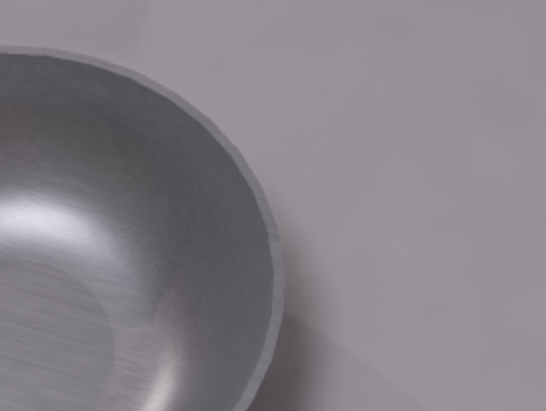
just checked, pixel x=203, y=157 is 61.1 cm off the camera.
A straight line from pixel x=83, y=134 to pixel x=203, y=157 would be 4.9 cm long.
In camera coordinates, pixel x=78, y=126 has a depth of 63.2 cm.
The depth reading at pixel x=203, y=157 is 61.1 cm.
